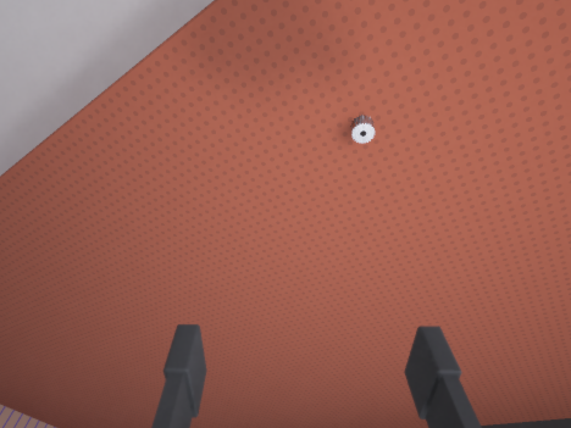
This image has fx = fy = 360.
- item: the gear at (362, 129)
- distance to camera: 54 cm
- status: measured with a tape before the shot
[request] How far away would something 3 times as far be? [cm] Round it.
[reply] 162
